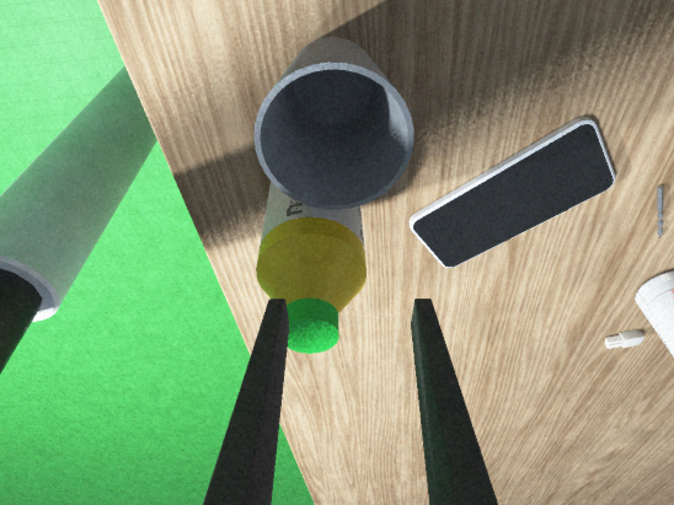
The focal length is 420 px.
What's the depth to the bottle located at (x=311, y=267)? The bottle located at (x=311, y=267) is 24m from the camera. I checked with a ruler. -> That 24m doesn't fit this picture. I'd estimate 0.218m.
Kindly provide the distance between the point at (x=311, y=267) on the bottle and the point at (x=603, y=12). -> 0.222m
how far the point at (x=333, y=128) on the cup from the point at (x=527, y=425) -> 0.551m
